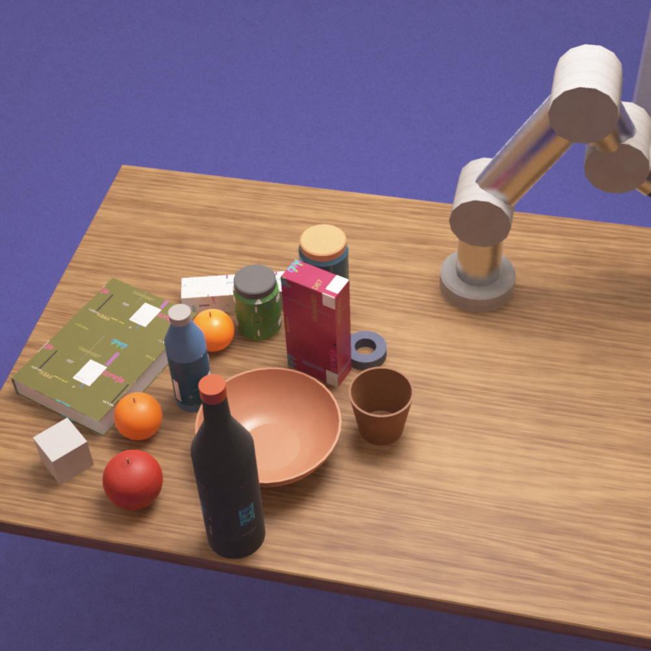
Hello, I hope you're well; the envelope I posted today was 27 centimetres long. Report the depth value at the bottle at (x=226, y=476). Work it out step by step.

Actual size ≈ 7.3 cm
Endpoints: (194, 471), (255, 461)
Size in pixels = sqrt((255 - 194)^2 + (471 - 461)^2) = 62 px
Focal length ≈ 1140 px
Depth = focal length * actual size / size in pixels = 1140 * 7.3 / 62 = 134.2 cm
